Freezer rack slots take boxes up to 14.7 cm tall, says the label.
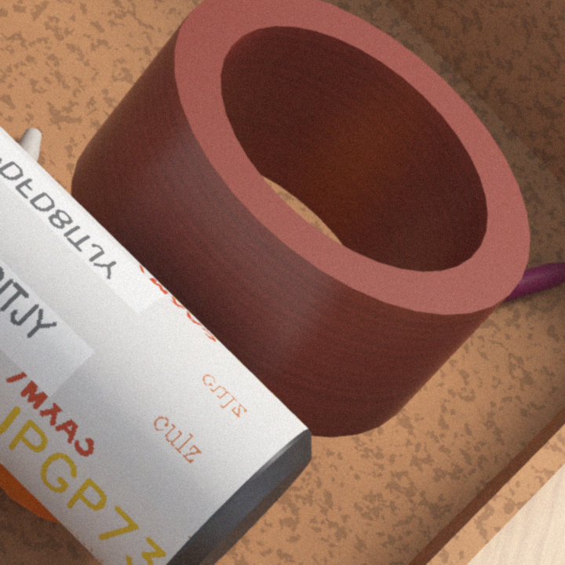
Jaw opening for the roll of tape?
The physical width of the roll of tape comes out to 9.9 cm.
